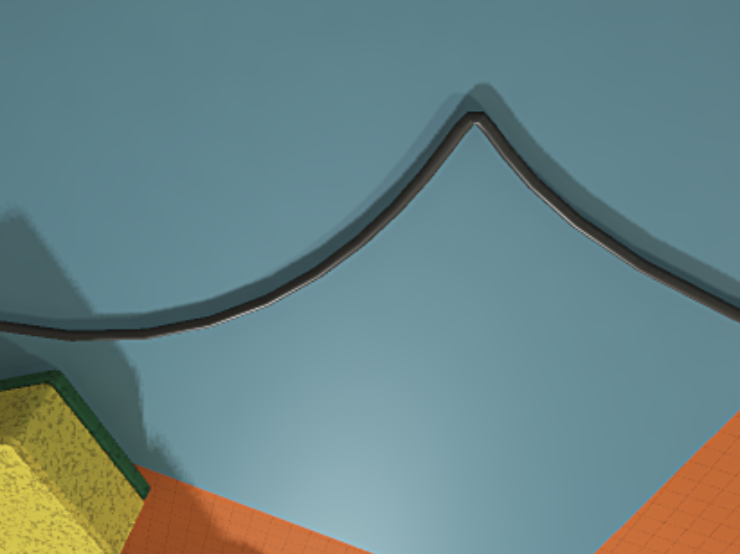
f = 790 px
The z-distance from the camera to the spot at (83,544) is 291 mm.
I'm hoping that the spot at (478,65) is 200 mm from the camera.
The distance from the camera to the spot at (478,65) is 187 mm.
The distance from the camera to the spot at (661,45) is 177 mm.
